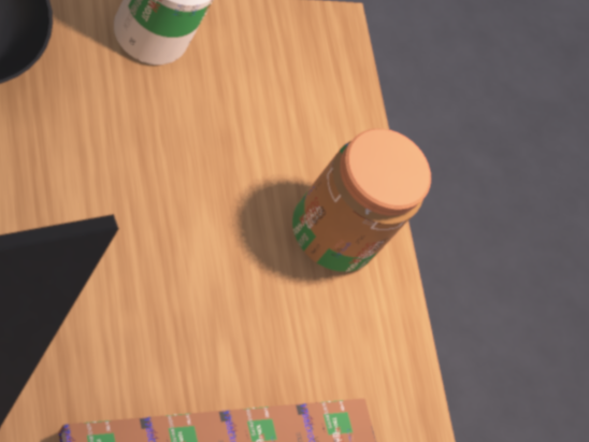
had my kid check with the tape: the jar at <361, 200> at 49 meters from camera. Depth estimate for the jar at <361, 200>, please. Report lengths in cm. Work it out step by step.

49 meters can't be right, so I'll go by the picture.
Physical size ≈ 7.3 cm
Edge pixels: (324, 168), (397, 231)
Size in the image = √((397 − 324)² + (231 − 168)²) = 96 px
Focal length ≈ 1620 px
Distance = focal length × physical size ÷ size in the image = 1620 × 7.3 ÷ 96 = 123.2 cm
